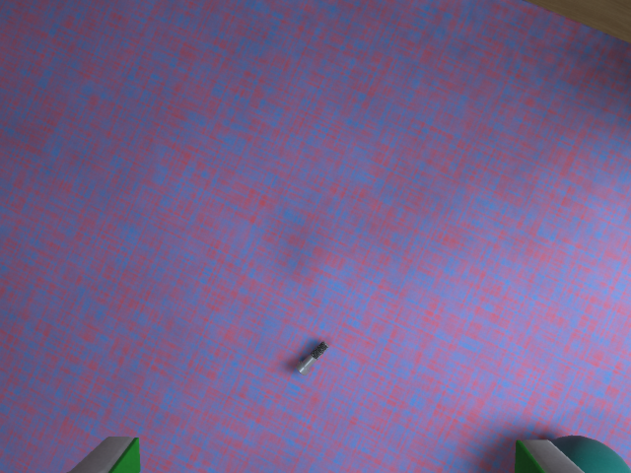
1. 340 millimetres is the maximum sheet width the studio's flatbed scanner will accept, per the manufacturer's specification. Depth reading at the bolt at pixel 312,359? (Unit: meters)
0.235 metres
